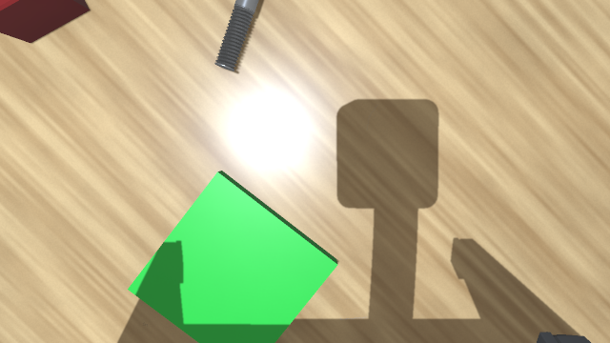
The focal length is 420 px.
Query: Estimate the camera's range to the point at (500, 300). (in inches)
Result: approx. 8.4 inches
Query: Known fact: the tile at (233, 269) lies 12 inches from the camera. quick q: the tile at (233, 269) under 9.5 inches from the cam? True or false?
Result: false
